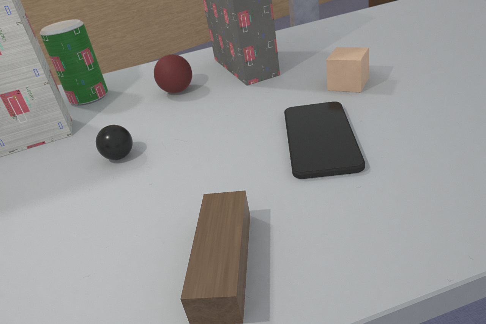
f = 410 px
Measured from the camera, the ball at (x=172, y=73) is 0.61 metres away.
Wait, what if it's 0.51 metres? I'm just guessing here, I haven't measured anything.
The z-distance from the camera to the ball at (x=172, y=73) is 0.61 metres.
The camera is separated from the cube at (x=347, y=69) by 0.54 metres.
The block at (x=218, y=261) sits 0.3 metres from the camera.
